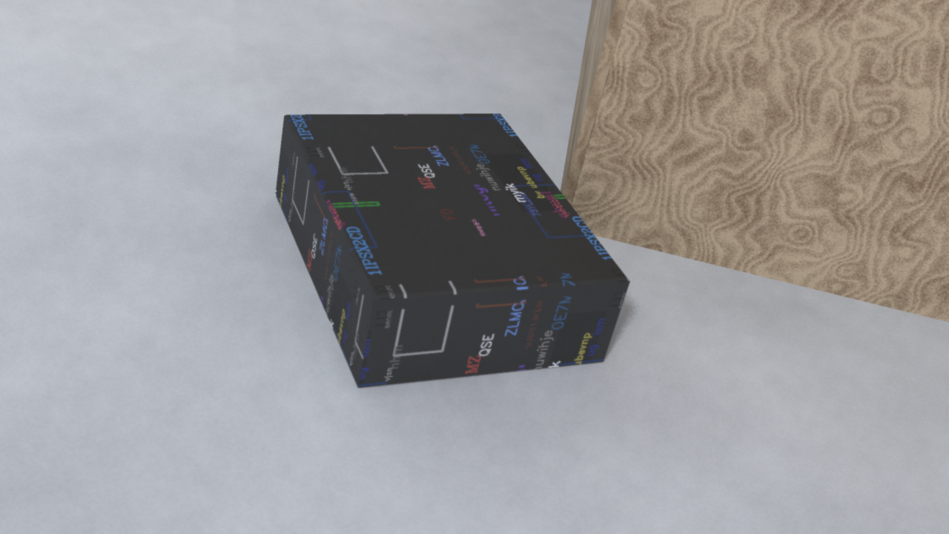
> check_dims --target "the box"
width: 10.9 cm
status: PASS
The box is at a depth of 39.3 cm.
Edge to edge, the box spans 10.9 cm.
